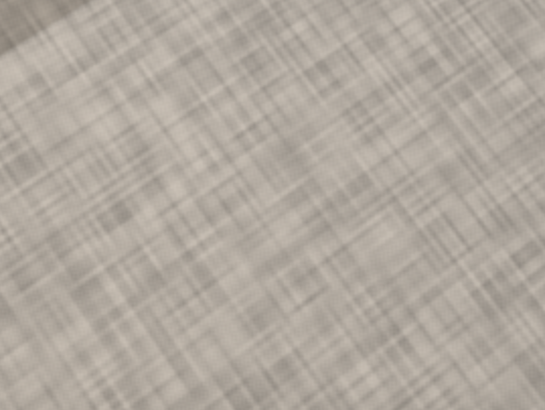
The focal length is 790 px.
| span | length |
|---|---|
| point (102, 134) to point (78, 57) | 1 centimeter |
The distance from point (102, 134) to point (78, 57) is 1 centimeter.
